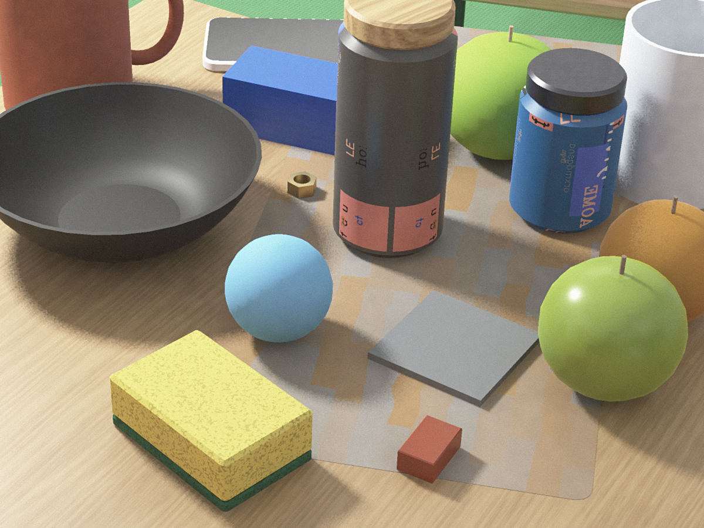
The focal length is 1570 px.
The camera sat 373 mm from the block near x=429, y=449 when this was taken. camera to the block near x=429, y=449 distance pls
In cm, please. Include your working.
Depth ≈ 37.3 cm (as stated)
Answer: 37.3 cm
